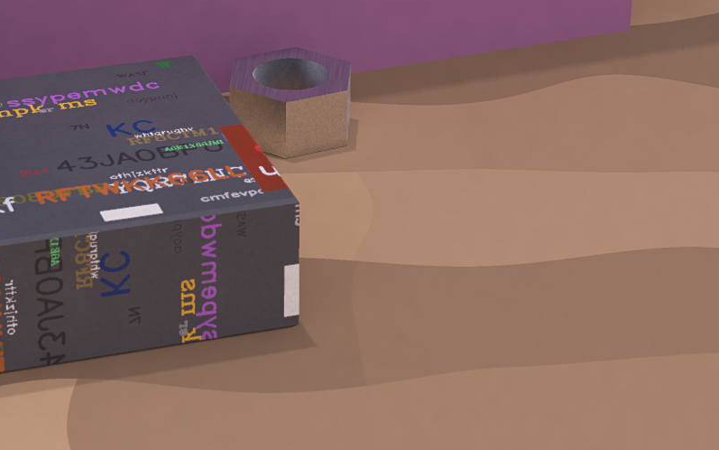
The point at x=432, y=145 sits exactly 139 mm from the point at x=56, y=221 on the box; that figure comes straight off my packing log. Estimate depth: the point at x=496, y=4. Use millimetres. 742
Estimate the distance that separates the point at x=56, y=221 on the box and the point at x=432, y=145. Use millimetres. 139
